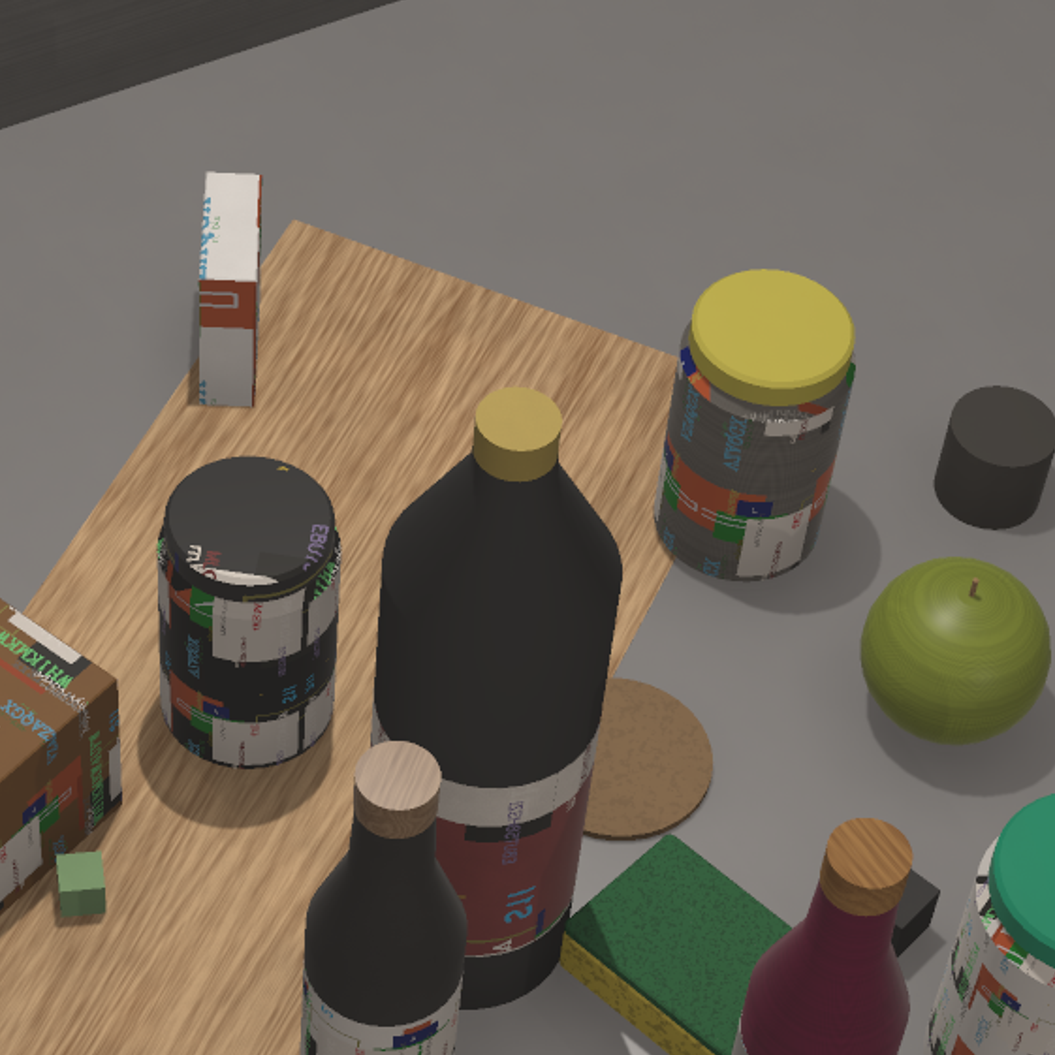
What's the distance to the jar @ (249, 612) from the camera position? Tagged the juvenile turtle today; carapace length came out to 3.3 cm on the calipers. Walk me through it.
Real size ≈ 7.4 cm
Edges: (158, 612), (337, 612)
Size in pixels = 337 - 158 = 179 px
Focal length ≈ 3270 px
Depth = focal length × real size / size in pixels = 3270 × 7.4 / 179 = 135.2 cm
